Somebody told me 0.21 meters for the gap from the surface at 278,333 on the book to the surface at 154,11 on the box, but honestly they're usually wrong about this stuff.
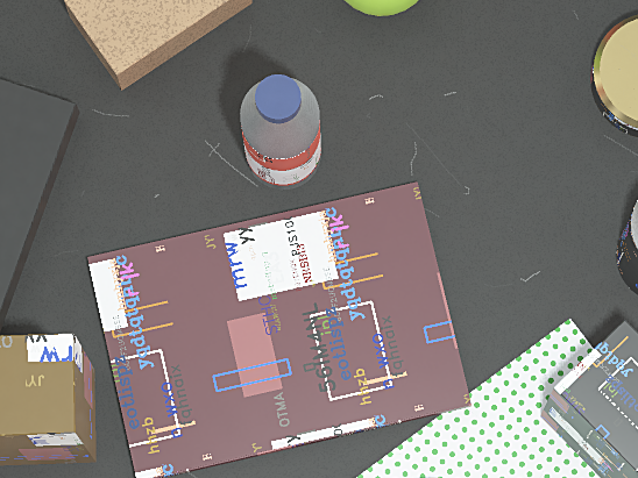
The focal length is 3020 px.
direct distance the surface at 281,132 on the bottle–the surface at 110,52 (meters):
0.17
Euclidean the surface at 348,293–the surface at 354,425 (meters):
0.09
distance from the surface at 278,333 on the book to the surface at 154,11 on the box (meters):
0.24
